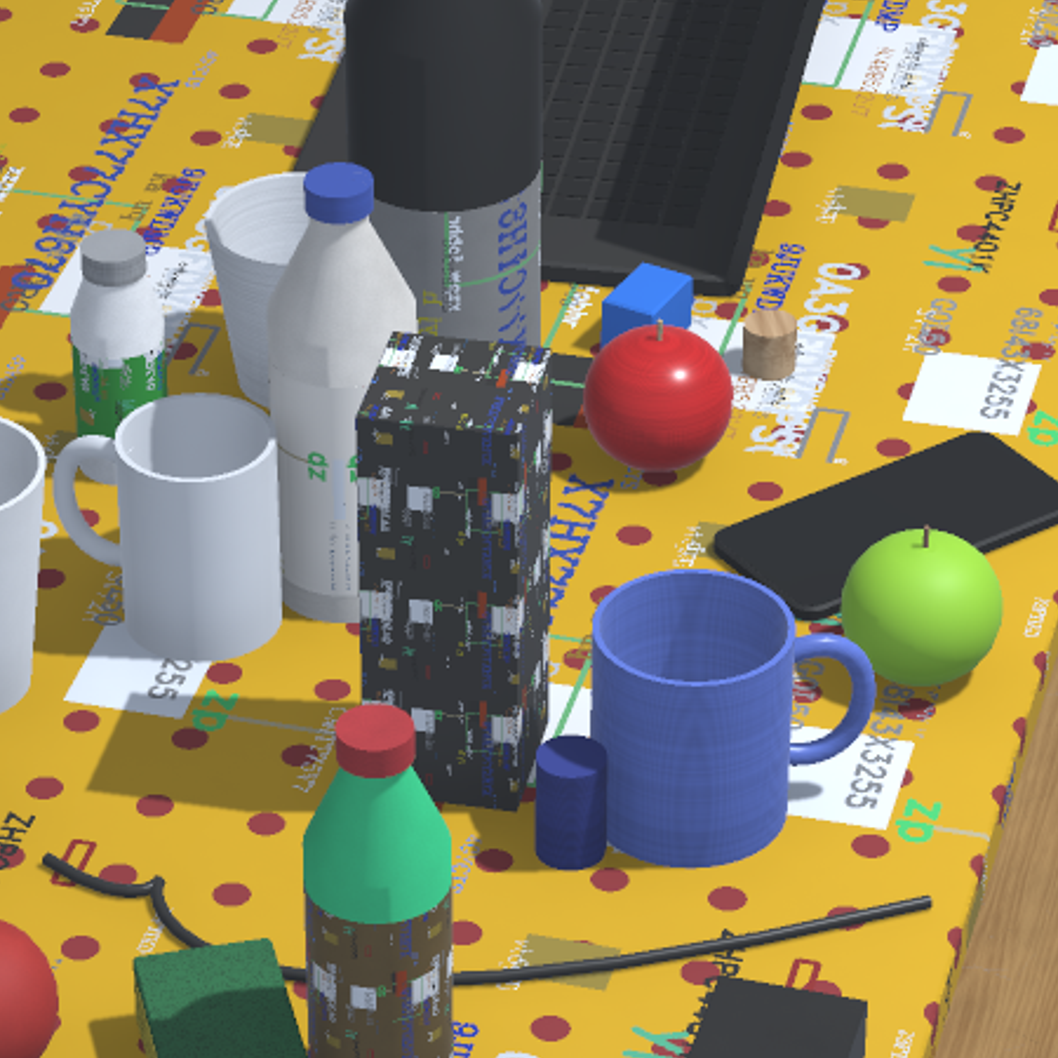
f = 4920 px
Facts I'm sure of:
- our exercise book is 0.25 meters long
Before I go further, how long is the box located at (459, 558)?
0.2 meters
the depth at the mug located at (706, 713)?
2.02 meters
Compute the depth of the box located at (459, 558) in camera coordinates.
2.03 meters
